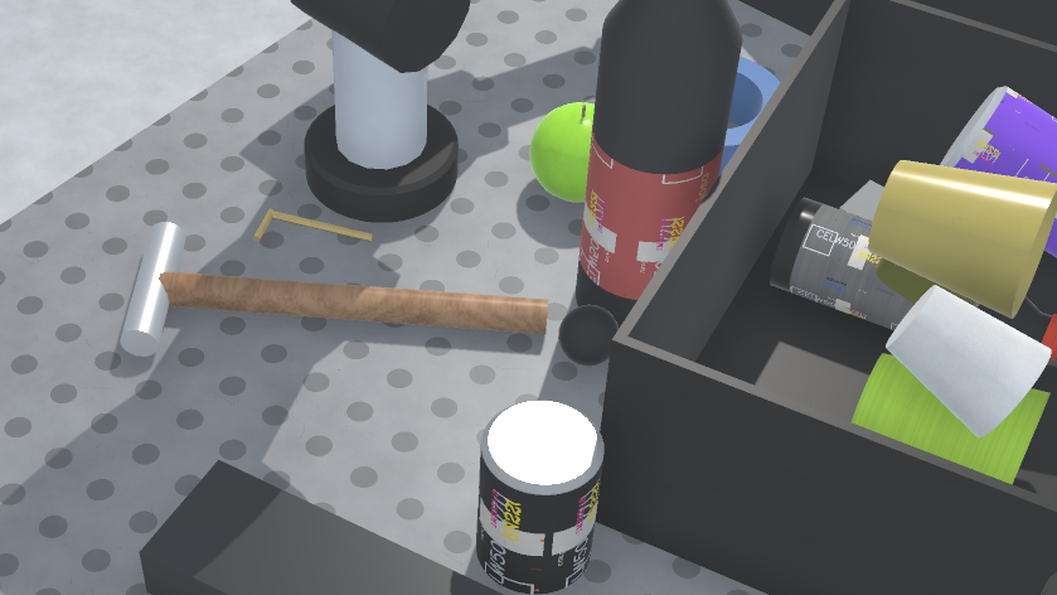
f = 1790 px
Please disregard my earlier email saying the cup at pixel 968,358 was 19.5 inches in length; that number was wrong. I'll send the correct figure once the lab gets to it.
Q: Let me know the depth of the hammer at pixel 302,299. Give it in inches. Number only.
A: 49.8
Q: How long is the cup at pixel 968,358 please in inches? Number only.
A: 3.3
